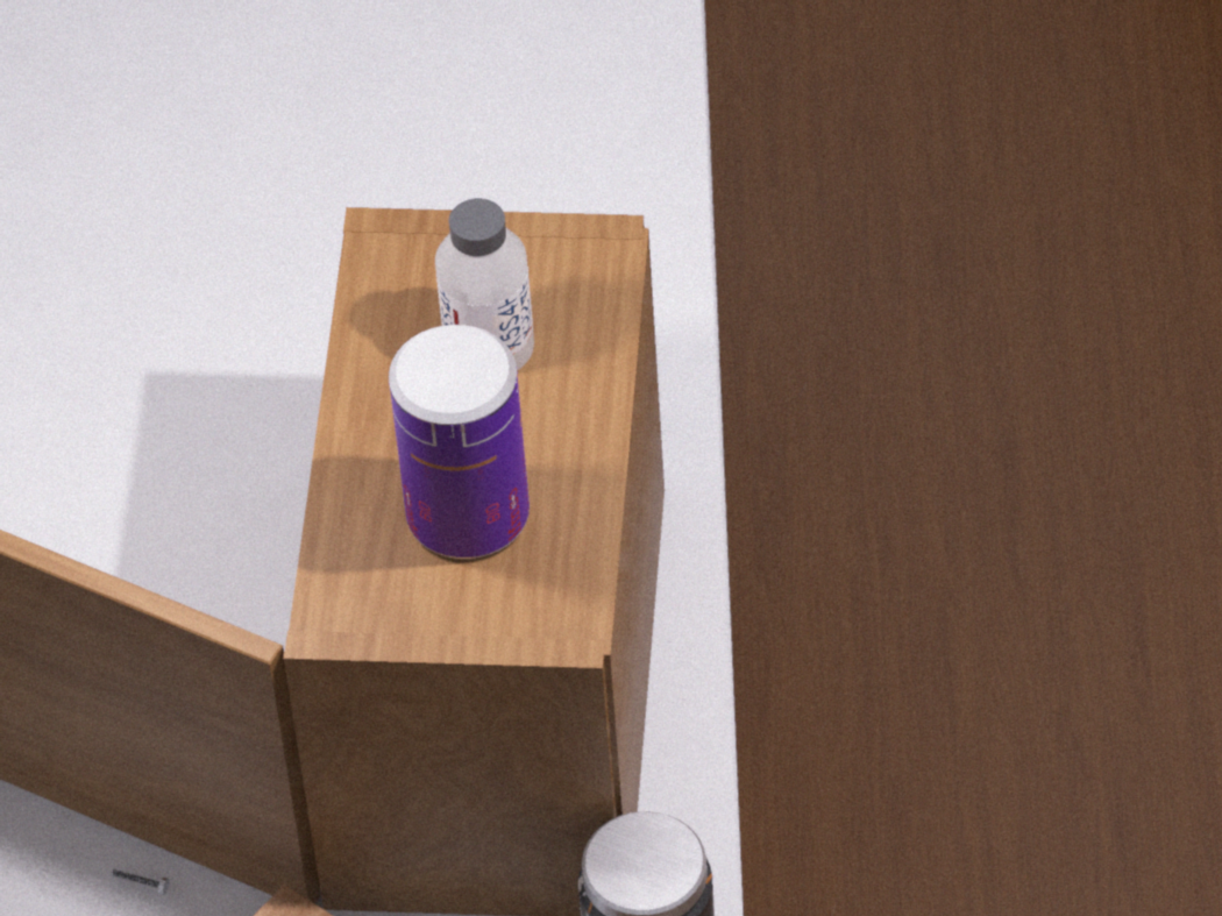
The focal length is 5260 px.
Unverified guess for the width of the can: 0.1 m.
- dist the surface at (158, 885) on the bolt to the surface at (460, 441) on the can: 0.38 m
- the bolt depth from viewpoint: 2.94 m
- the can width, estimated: 0.06 m
